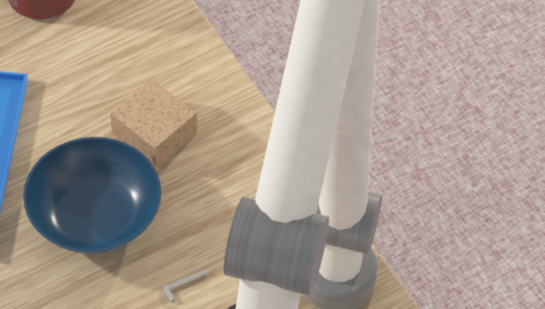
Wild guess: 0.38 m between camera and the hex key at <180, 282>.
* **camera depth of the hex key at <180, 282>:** 2.05 m
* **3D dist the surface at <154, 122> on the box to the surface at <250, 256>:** 0.67 m
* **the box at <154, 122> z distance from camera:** 2.12 m
